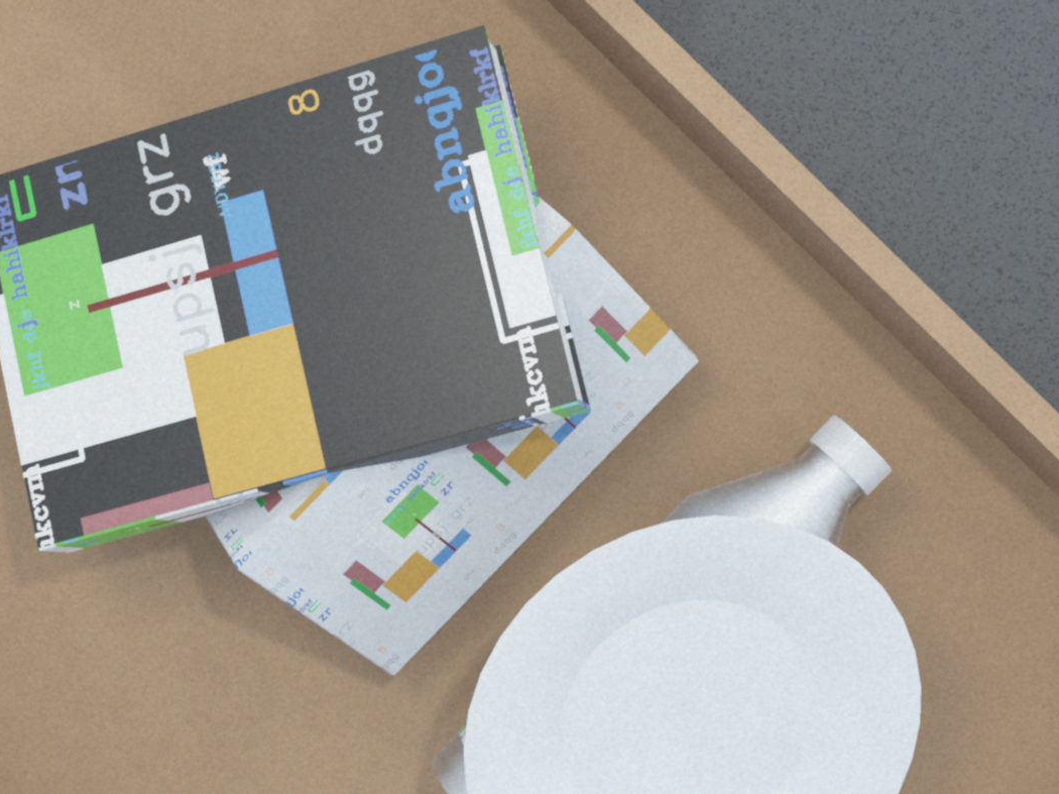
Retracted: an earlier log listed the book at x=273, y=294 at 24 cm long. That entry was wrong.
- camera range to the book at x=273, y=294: 64.4 cm.
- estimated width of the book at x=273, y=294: 13.8 cm.
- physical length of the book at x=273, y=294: 20.2 cm.
